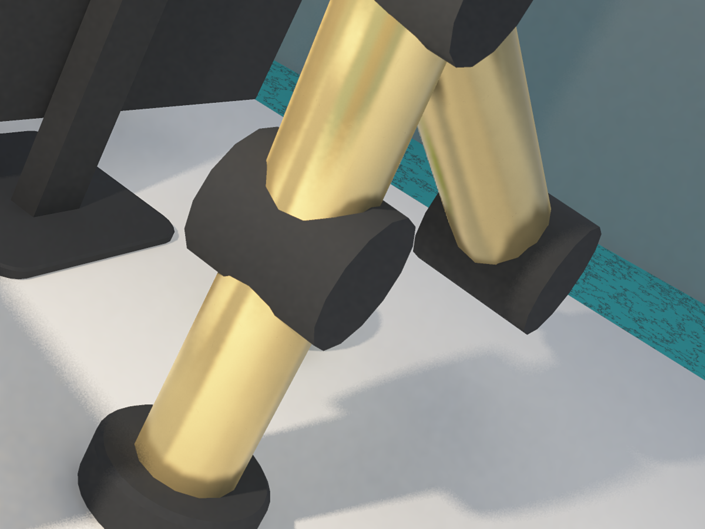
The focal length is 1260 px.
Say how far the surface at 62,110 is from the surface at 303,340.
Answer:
354 mm
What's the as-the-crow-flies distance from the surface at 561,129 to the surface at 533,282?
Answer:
3224 mm
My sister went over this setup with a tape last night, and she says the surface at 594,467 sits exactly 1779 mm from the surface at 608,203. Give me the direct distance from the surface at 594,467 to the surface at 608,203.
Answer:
1779 mm
